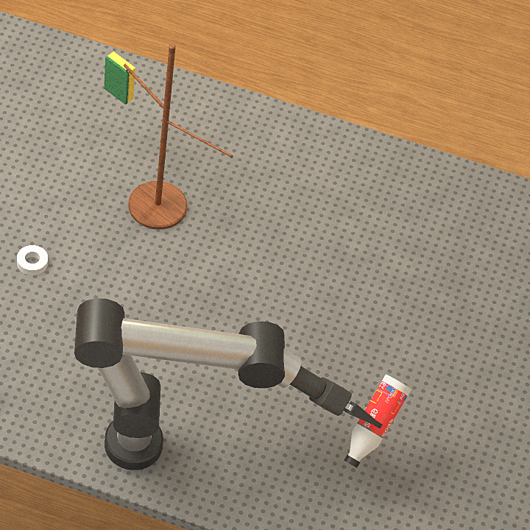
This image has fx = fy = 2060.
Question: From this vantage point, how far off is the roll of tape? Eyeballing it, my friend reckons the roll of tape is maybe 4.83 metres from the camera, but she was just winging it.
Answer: The distance from the camera to the roll of tape is 4.35 metres.

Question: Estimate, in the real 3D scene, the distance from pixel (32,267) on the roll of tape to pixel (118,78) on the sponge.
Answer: Straight-line distance, pixel (32,267) on the roll of tape to pixel (118,78) on the sponge: 0.44 metres.

